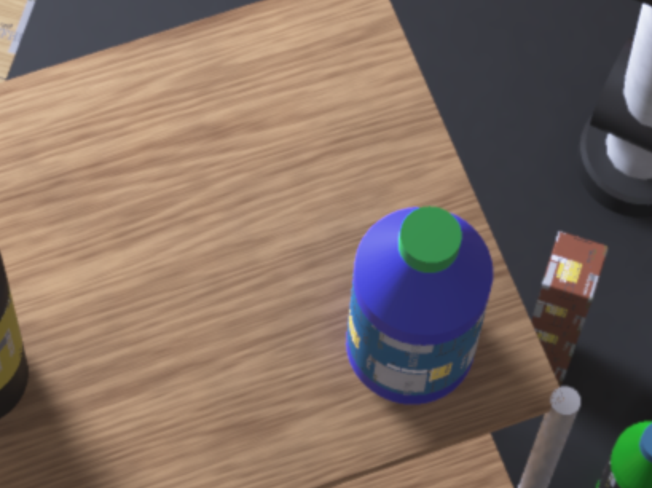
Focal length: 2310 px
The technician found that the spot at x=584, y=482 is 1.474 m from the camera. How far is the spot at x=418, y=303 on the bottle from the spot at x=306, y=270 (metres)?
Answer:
0.113
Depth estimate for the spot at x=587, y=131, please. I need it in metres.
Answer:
1.543
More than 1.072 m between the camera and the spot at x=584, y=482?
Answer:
yes
